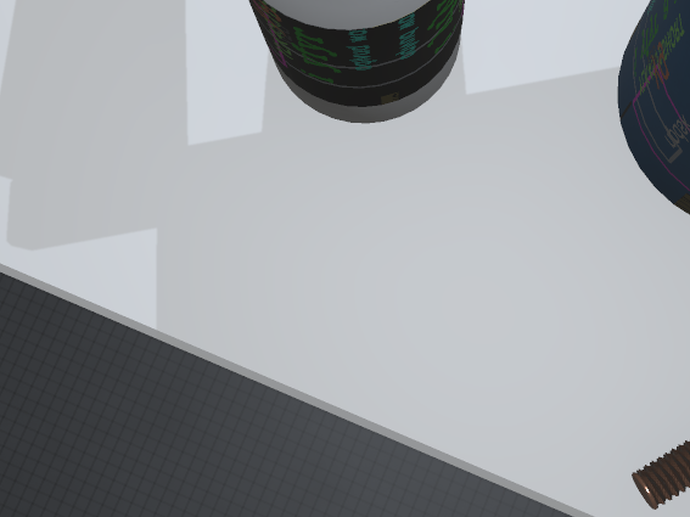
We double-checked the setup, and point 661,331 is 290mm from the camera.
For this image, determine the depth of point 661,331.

290mm

